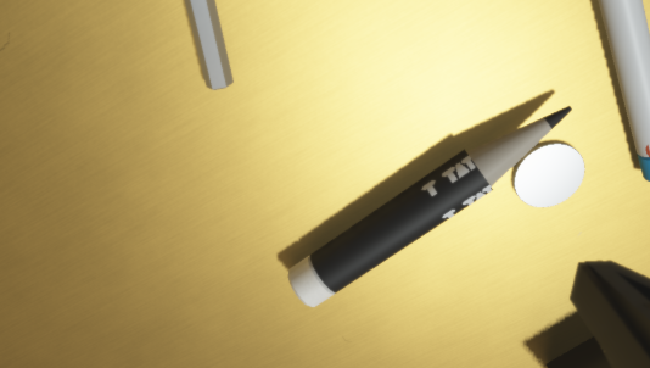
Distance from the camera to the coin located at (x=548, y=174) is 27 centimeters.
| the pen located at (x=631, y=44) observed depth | 24 centimeters |
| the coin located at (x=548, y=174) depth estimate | 27 centimeters |
